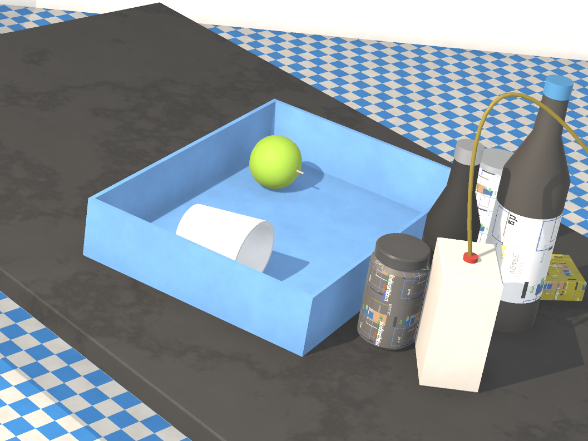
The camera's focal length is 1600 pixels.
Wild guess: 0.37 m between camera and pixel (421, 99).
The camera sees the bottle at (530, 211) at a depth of 1.76 m.
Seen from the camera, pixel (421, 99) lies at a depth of 4.37 m.
